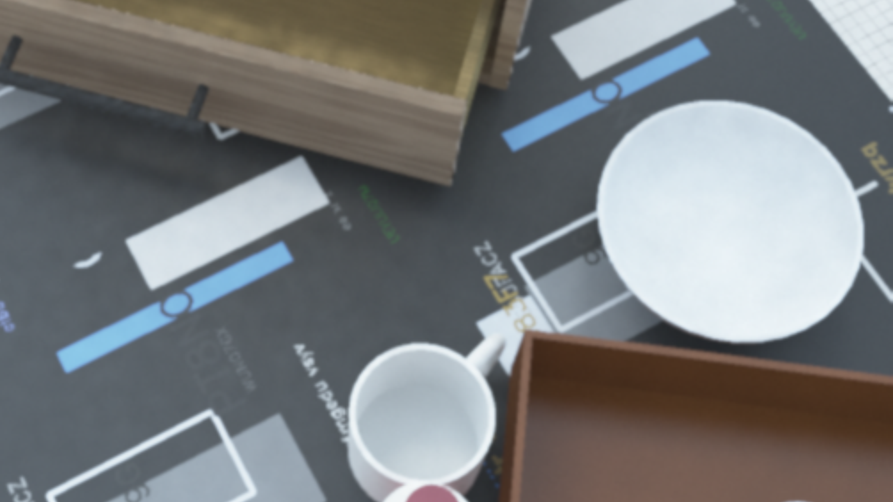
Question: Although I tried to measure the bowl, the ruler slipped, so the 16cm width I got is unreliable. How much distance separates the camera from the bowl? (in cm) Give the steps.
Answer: Real span ≈ 16.7 cm
Edges: (600, 221), (861, 221)
Span in pixels = 861 − 600 = 261 px
Focal length ≈ 1400 px
Distance from the camera = focal length × real span ÷ span in pixels = 1400 × 16.7 ÷ 261 = 89.6 cm
